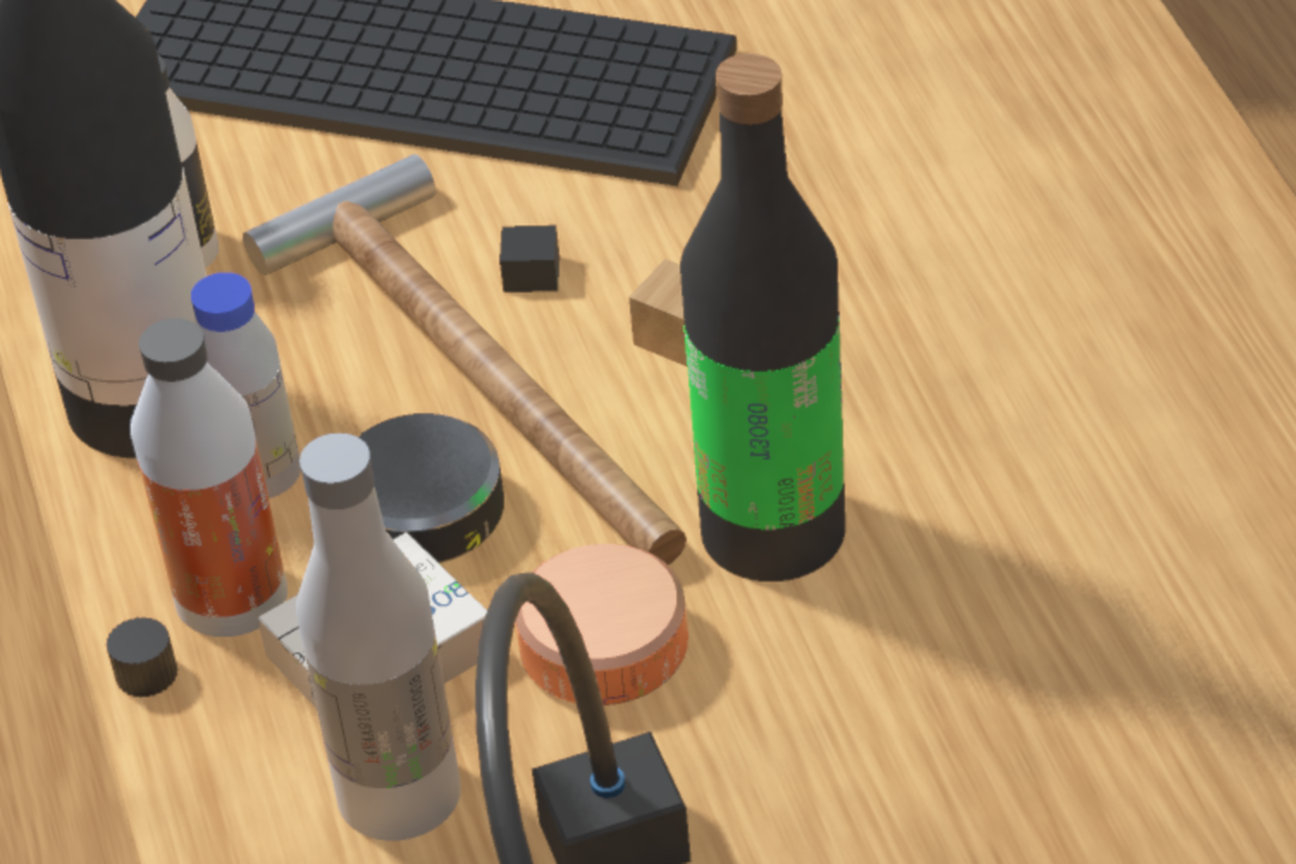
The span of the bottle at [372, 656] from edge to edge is 6 centimeters.
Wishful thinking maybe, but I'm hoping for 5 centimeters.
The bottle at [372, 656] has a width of 6 centimeters.
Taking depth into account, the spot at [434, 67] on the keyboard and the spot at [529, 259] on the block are 19 centimeters apart.
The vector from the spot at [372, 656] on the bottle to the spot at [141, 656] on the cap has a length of 20 centimeters.
